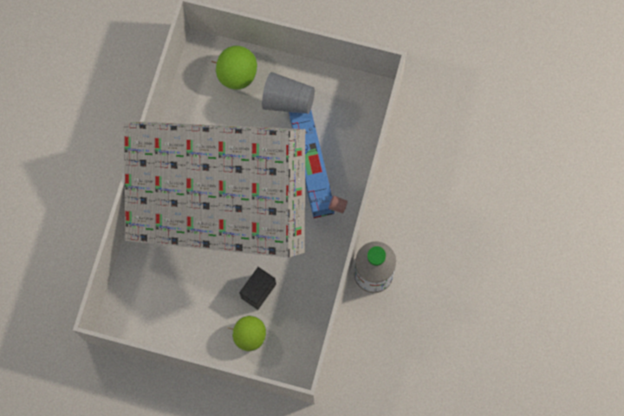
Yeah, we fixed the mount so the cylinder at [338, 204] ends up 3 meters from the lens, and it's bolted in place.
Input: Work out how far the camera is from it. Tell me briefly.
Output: Using the given value, 3 meters.
